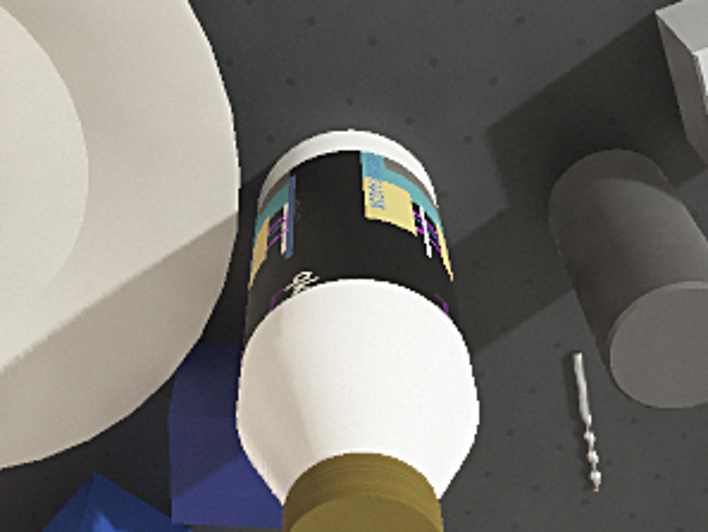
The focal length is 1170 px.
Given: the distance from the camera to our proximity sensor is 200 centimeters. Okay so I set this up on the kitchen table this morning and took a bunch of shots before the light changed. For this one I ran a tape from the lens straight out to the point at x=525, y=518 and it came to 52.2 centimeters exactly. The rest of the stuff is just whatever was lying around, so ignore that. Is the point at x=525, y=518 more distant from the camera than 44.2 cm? Yes
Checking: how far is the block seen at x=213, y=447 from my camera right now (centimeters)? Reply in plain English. The camera is 43.7 cm from the block seen at x=213, y=447.
